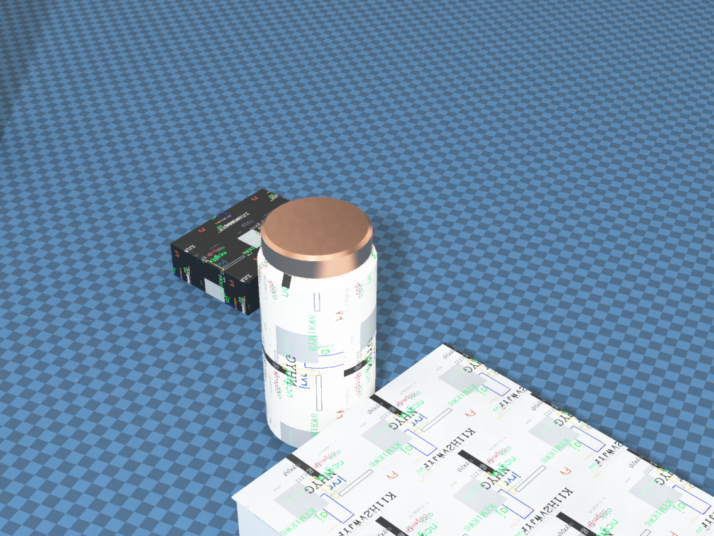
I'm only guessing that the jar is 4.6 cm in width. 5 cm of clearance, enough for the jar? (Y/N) N
